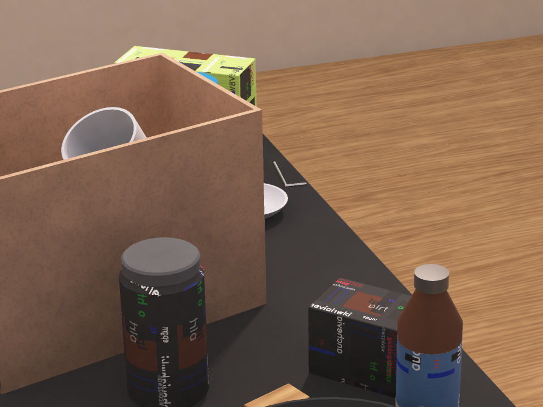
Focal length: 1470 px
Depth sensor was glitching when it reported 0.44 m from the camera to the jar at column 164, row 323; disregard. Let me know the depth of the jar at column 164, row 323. 1.32 m
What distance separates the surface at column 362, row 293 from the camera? 1.41 m
